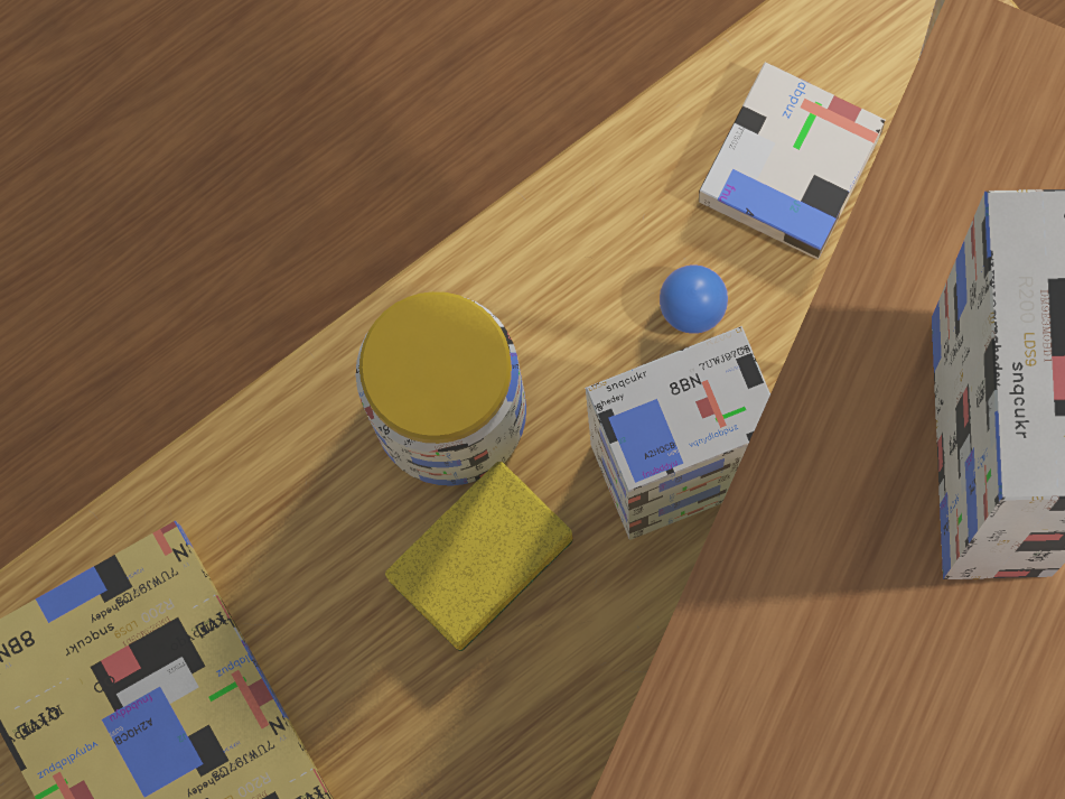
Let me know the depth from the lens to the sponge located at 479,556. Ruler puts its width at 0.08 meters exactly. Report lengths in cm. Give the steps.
True size = 8.0 cm, as given
Edge pixels: (441, 516), (518, 594)
Apparent size = sqrt((518 - 441)^2 + (594 - 516)^2) = 110 px
Focal length ≈ 3010 px
Distance = focal length * true size / apparent size = 3010 * 8.0 / 110 = 218.9 cm
